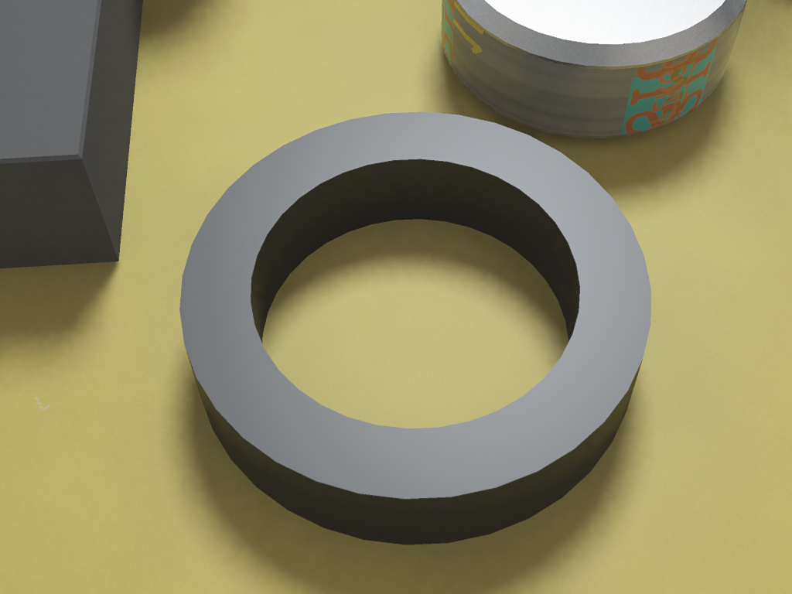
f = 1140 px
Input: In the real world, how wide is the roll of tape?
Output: 10.7 cm.
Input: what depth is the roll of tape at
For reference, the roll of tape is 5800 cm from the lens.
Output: That 5800 cm doesn't fit this picture. I'd estimate 23.7 cm.
